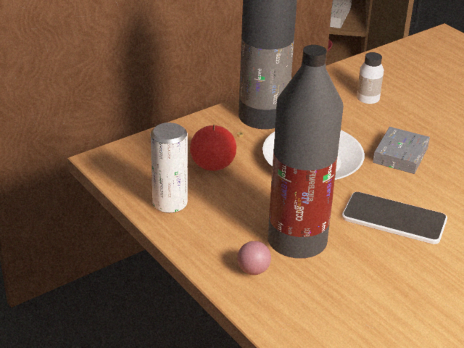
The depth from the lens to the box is 58.1 in.
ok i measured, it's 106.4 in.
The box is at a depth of 106.4 in.
